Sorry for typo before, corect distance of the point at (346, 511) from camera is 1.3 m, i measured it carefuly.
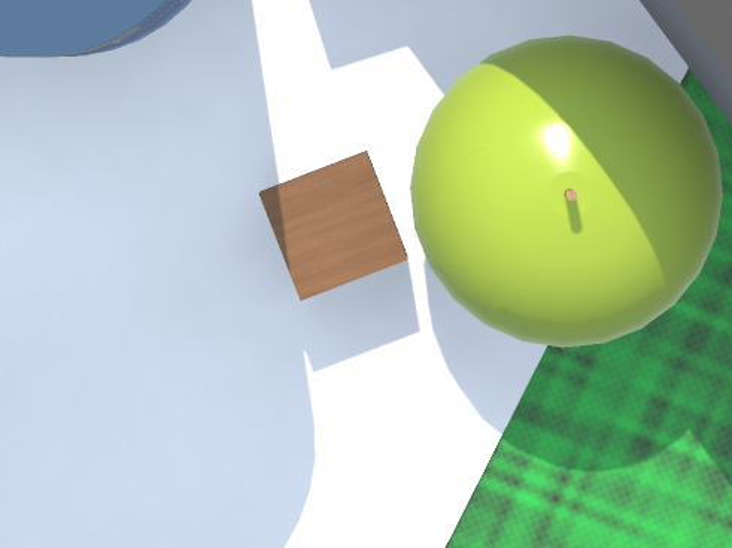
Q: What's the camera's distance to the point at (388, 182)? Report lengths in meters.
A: 1.3 m.
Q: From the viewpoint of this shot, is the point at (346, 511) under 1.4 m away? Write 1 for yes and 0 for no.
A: 1
